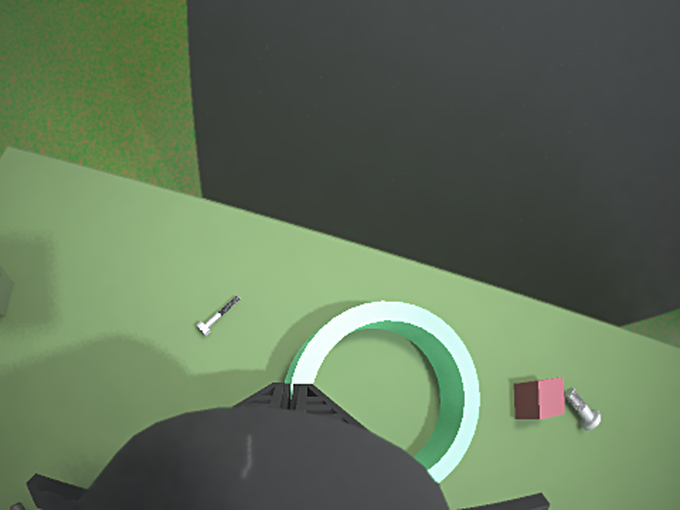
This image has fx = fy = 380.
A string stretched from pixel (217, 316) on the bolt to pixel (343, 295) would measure 0.07 m.
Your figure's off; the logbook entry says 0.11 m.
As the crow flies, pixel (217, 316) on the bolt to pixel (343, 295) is 0.11 m.
